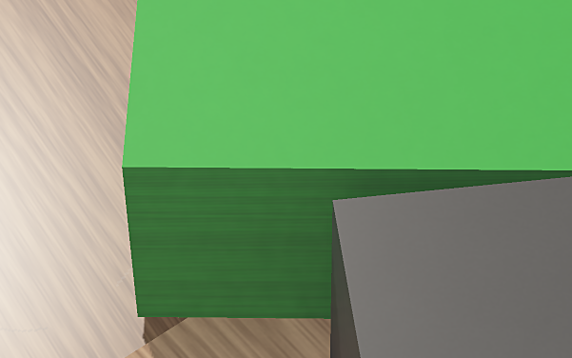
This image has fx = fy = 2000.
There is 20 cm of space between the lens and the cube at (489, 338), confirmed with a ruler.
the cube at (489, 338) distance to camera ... 20 cm
